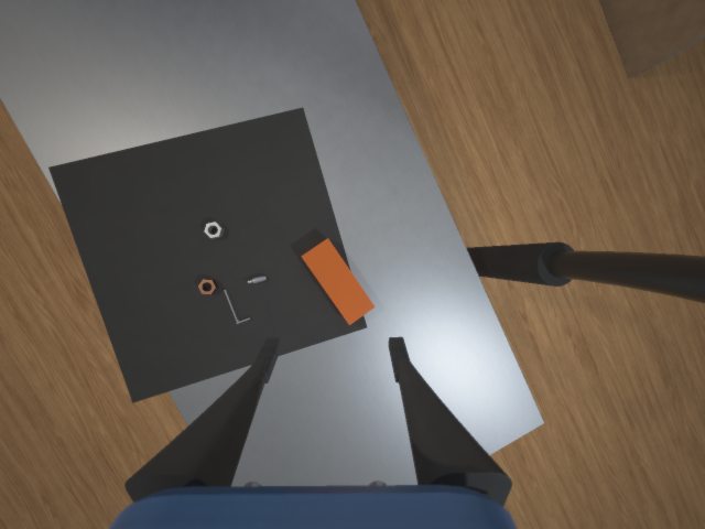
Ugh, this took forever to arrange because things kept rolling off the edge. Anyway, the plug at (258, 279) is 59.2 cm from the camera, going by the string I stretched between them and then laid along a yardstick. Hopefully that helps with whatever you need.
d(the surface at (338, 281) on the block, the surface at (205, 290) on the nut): 31.2 cm
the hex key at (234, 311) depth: 59.7 cm
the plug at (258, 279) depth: 59.2 cm
